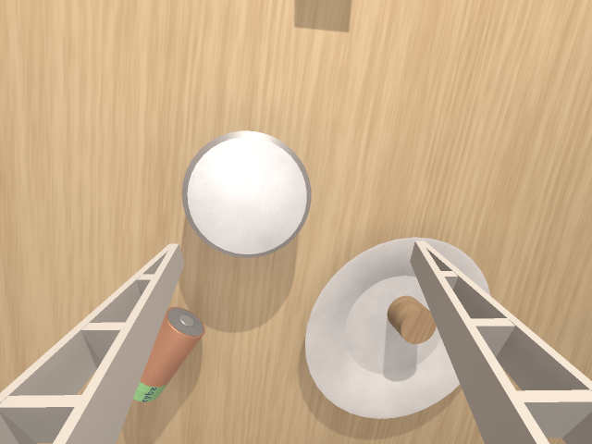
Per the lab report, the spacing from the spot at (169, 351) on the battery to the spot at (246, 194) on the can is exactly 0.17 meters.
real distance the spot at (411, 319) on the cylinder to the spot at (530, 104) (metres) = 0.282
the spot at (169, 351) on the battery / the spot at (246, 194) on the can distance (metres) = 0.17
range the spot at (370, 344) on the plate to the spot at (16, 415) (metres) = 0.355
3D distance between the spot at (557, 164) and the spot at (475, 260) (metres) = 0.152
